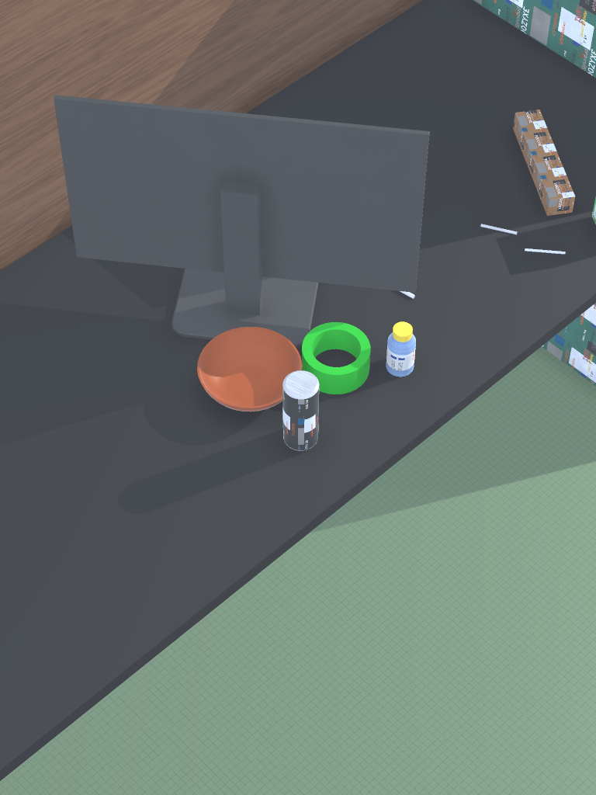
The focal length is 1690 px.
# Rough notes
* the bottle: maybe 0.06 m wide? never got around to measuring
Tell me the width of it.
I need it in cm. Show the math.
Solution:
Distance ≈ 259.4 cm
Edges: (388, 348), (415, 350)
Size in the image = √((415 − 388)² + (350 − 348)²) = 27 px
Actual size = distance × size in the image ÷ focal length = 259.4 × 27 ÷ 1690 = 4.1 cm
